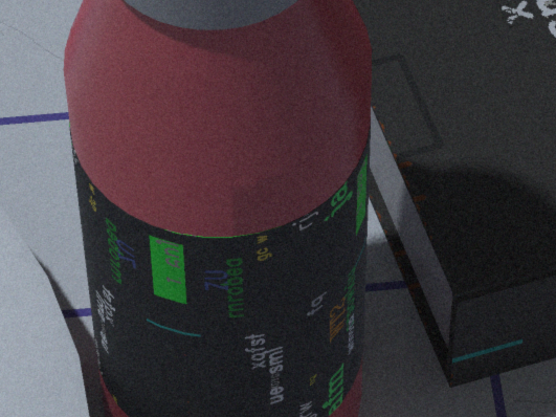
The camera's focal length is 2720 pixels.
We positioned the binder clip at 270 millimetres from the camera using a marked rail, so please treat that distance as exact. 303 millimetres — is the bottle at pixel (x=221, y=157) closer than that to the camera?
Nope
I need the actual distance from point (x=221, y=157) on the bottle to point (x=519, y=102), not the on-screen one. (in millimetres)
Approx. 98 millimetres
